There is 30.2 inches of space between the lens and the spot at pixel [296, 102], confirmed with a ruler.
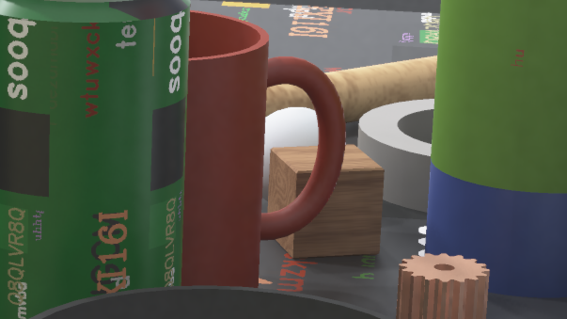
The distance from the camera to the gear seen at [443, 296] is 22.5 inches.
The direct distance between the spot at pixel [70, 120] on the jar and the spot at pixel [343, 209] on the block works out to 6.5 inches.
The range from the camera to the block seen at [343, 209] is 25.2 inches.
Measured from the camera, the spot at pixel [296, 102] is 30.2 inches away.
